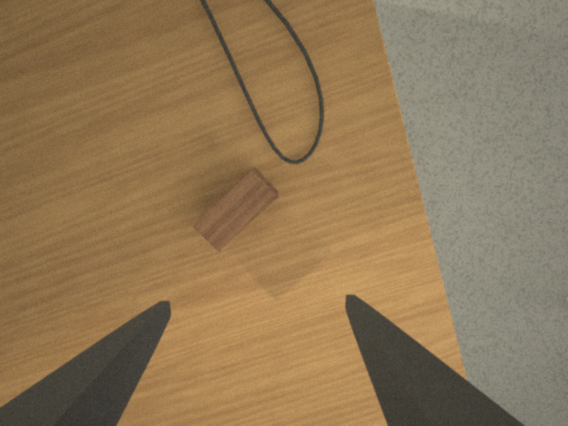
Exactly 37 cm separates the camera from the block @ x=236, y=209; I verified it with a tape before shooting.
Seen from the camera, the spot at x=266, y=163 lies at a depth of 41 cm.
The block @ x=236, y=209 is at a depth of 37 cm.
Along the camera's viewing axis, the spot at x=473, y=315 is 156 cm out.
